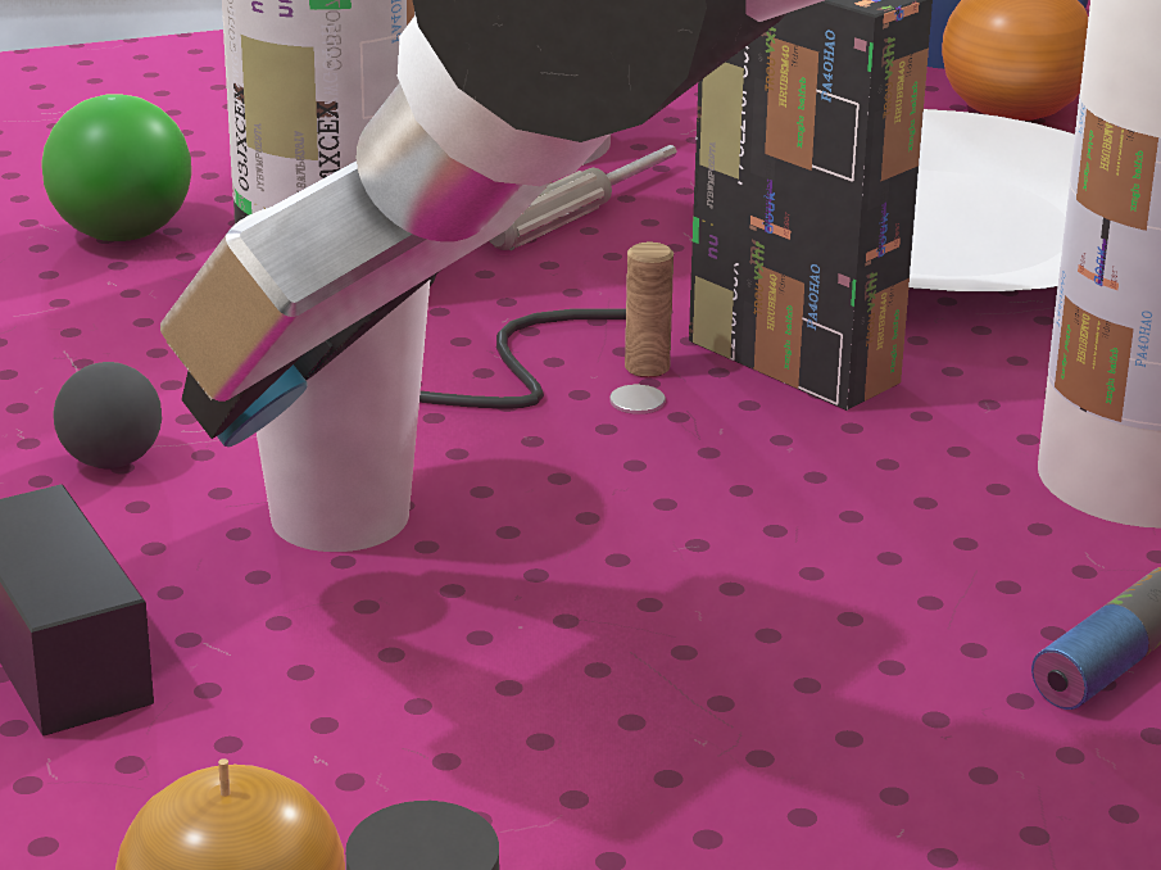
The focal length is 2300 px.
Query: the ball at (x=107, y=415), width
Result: 3.8 centimeters
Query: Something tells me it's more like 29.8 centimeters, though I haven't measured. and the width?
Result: 3.8 centimeters
